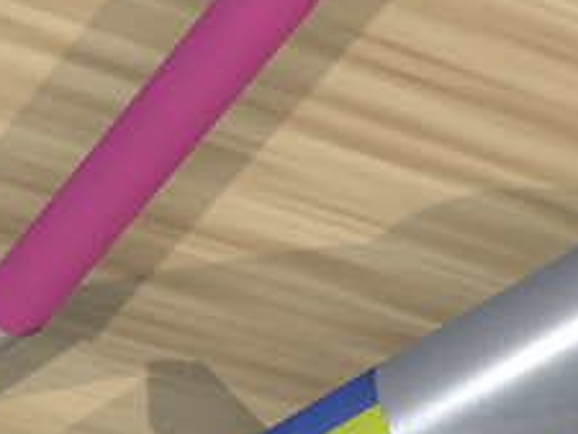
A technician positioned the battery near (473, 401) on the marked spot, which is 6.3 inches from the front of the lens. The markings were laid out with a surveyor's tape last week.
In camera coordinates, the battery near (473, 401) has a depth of 6.3 inches.
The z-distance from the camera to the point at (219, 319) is 7.2 inches.
